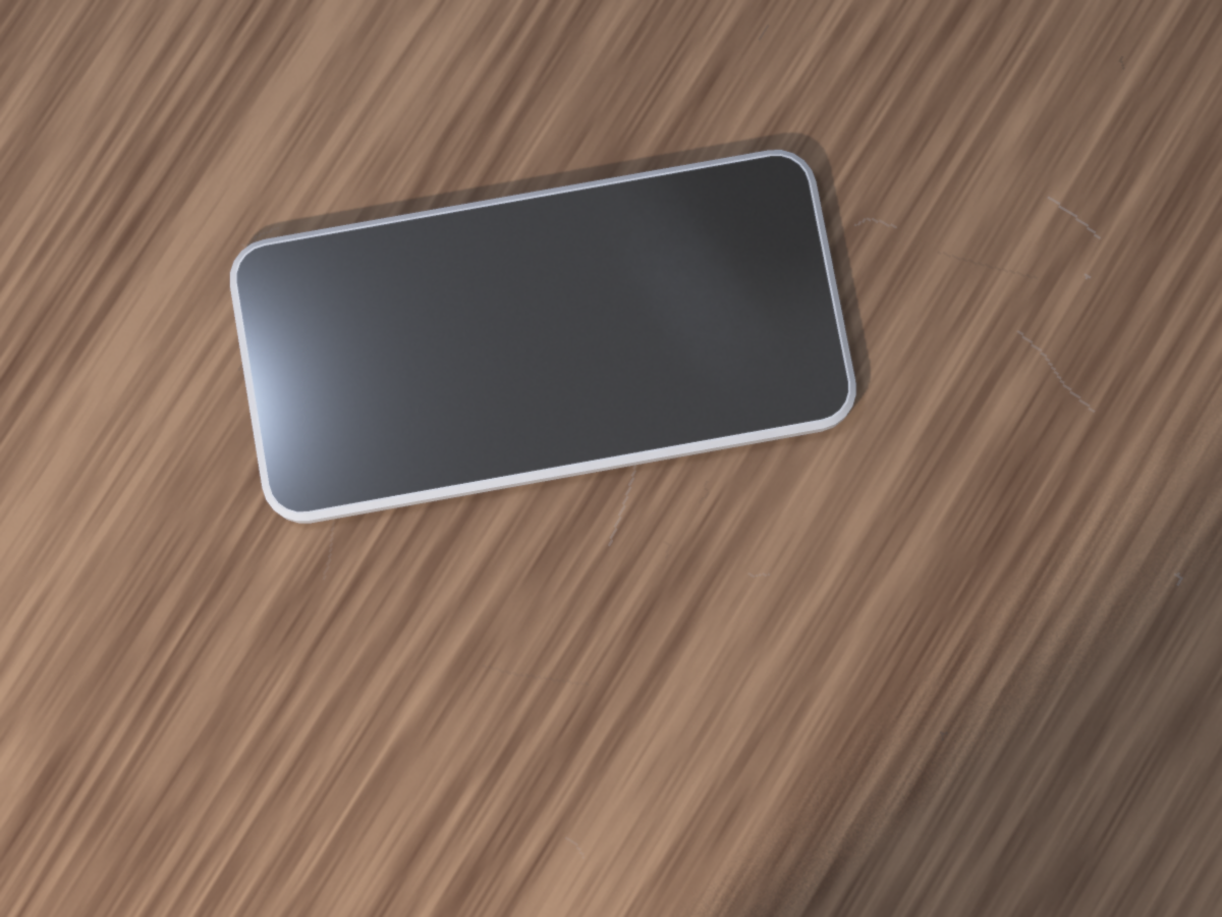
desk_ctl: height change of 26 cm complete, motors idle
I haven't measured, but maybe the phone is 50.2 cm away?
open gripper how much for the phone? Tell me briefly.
About 7.2 cm across.
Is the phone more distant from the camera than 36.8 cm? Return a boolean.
True
